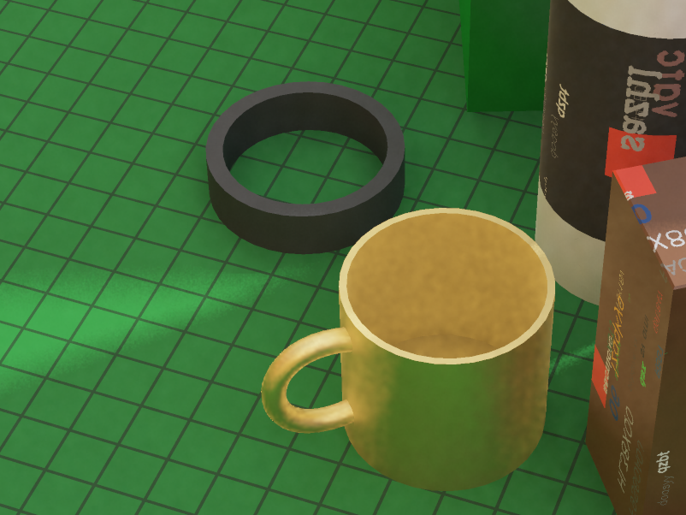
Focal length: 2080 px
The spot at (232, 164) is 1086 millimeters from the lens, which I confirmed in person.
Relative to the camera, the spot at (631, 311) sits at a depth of 841 millimeters.
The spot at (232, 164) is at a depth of 1086 millimeters.
